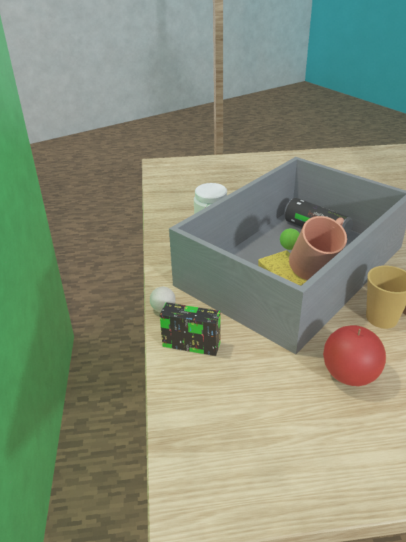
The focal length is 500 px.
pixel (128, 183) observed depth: 2631 millimeters.
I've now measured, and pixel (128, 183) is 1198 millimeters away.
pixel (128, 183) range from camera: 1198 millimeters.
